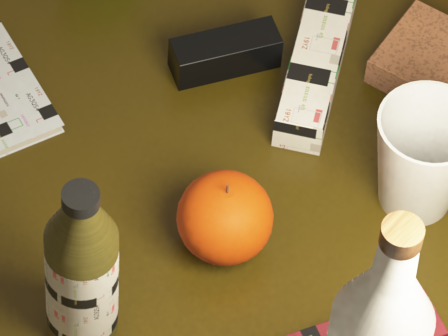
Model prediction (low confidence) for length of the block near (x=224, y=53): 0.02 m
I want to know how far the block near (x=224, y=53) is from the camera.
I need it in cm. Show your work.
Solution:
Actual size ≈ 10.6 cm
Endpoints: (168, 66), (282, 39)
Size in pixels = √((282 − 168)² + (66 − 39)²) = 117 px
Focal length ≈ 1950 px
Distance from the camera = focal length × actual size ÷ size in pixels = 1950 × 10.6 ÷ 117 = 176.7 cm
